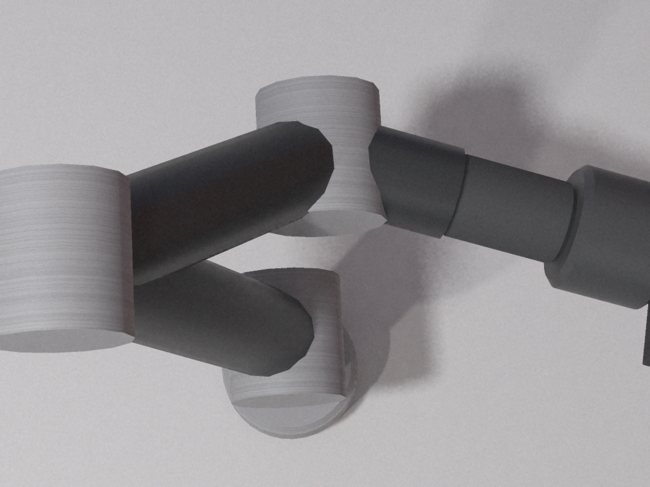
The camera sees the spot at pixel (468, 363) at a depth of 1175 millimetres.
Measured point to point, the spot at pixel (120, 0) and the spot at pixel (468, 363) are 332 millimetres apart.
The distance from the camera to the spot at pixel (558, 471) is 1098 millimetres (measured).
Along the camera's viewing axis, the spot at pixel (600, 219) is 883 millimetres out.
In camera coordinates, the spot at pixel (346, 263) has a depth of 1124 millimetres.
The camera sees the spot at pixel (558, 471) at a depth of 1098 millimetres.
